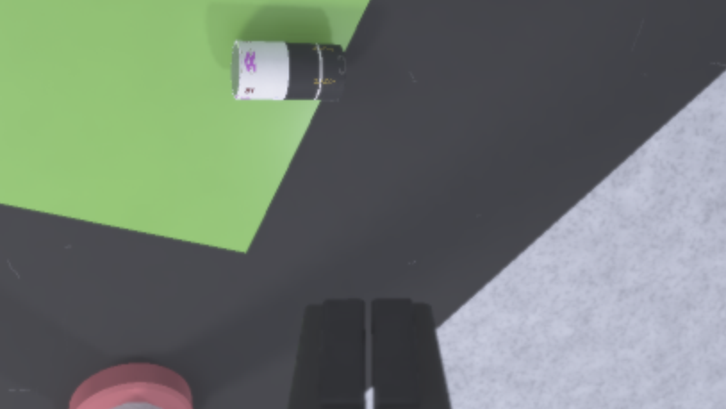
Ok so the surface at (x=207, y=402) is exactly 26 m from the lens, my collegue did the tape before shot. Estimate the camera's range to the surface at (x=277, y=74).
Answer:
18 inches
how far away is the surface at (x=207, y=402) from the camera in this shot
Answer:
I think there's been a mix-up: it looks like 26 inches, not 26 m.
